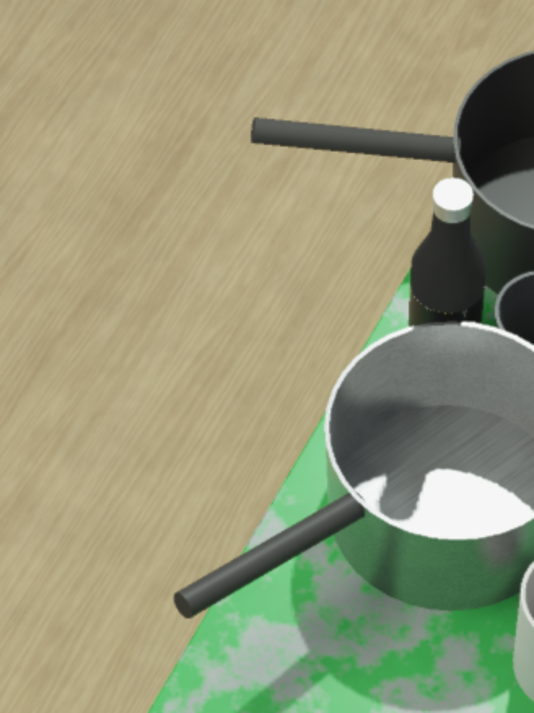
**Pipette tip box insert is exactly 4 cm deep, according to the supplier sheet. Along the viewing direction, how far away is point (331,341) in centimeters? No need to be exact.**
333

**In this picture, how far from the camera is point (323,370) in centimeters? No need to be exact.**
331

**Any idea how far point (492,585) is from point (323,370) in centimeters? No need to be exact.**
100

